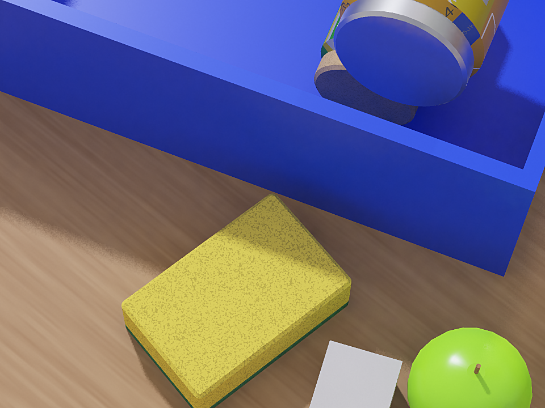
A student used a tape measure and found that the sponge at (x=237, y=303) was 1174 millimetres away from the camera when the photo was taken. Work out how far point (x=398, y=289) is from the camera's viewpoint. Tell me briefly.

Point (x=398, y=289) has a depth from the camera of 1227 millimetres.

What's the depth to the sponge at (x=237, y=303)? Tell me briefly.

The sponge at (x=237, y=303) has a depth from the camera of 1174 millimetres.

